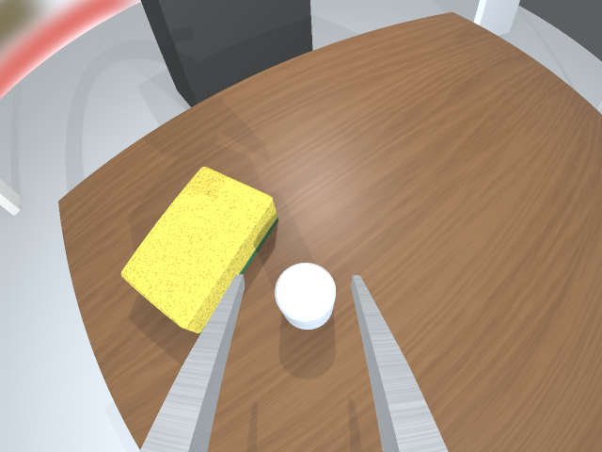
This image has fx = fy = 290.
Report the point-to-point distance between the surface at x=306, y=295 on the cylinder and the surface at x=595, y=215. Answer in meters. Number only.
0.361
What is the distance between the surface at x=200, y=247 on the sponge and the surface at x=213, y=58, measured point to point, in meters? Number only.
1.089
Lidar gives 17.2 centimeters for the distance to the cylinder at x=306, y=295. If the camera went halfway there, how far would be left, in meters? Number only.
0.086
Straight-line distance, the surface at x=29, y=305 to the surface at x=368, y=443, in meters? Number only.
1.441
